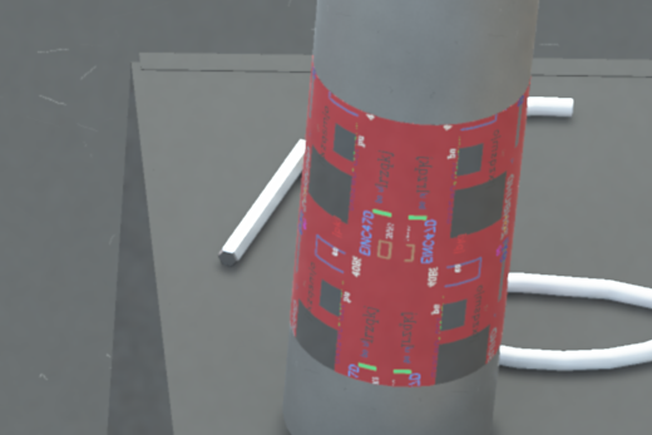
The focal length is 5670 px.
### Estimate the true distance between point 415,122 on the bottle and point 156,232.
roughly 0.7 feet

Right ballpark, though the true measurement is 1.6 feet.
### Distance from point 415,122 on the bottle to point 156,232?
1.6 feet

